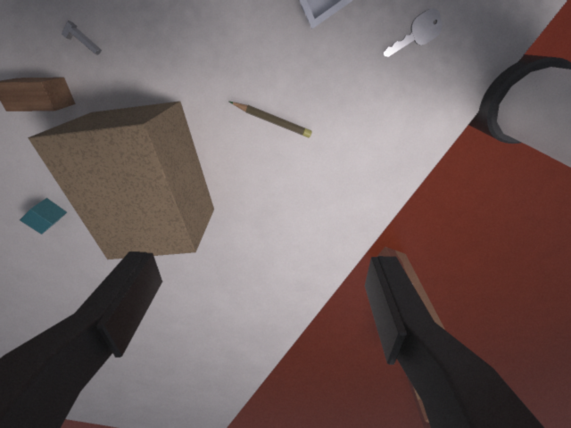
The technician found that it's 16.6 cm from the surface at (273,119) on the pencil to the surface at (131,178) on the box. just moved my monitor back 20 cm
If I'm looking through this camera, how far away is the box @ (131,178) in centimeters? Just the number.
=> 26.8
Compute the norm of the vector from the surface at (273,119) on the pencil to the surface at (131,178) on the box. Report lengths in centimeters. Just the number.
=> 16.6
